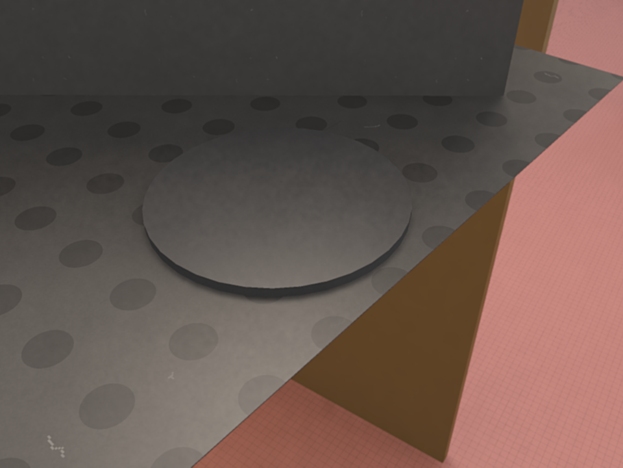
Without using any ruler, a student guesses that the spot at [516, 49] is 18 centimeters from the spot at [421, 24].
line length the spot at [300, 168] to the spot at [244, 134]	3.6 centimeters
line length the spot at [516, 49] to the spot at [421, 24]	9.4 centimeters
